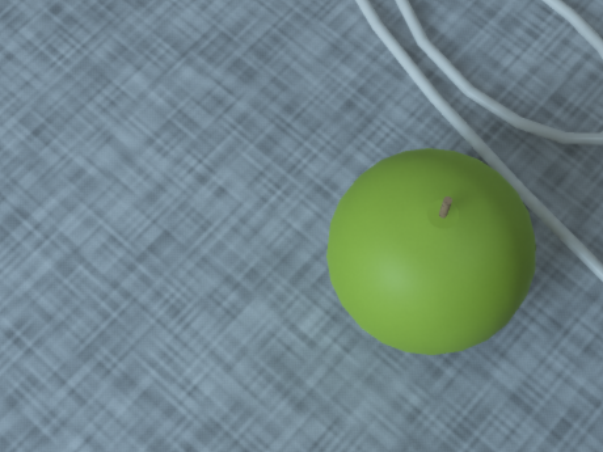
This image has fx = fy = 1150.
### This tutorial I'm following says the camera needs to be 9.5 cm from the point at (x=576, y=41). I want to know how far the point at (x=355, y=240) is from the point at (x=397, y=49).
approx. 10.7 cm

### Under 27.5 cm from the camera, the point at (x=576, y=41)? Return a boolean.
false

